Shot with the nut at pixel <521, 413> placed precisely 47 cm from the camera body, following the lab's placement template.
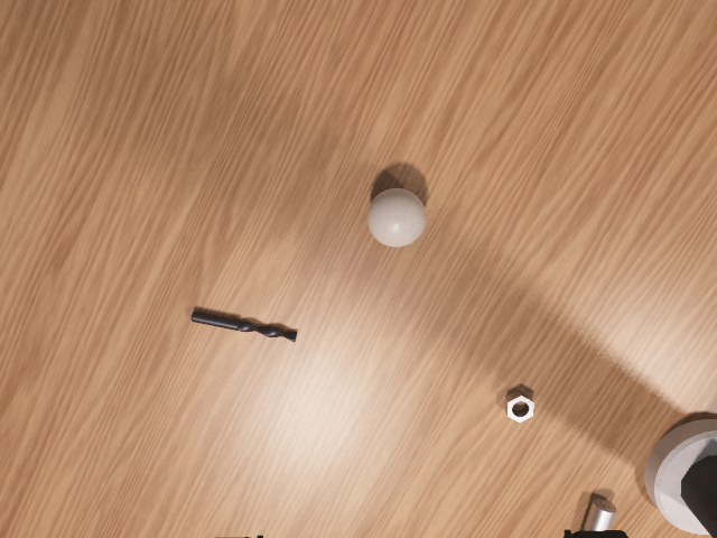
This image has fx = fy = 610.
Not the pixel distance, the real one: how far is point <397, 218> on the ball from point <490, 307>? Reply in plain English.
Straight-line distance, point <397, 218> on the ball to point <490, 307>: 11 cm.
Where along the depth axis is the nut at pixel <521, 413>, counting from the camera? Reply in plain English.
Along the camera's viewing axis, the nut at pixel <521, 413> is 47 cm out.
